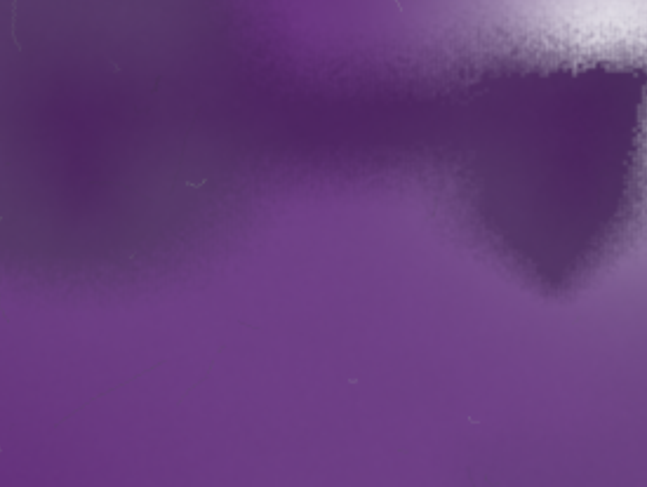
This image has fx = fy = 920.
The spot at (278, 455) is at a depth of 0.17 m.
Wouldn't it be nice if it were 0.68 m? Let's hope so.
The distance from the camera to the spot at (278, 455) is 0.17 m.
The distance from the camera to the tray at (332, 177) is 0.14 m.
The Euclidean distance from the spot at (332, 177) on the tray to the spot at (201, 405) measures 0.05 m.
